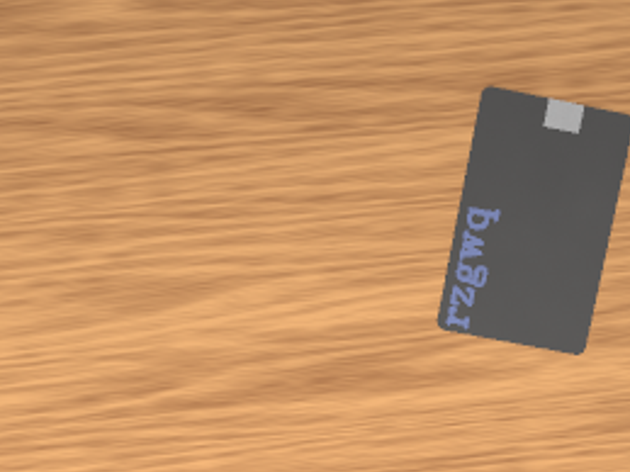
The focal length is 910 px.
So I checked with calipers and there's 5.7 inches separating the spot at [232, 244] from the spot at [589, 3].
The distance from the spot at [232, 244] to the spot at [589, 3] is 5.7 inches.
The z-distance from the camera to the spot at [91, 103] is 12.7 inches.
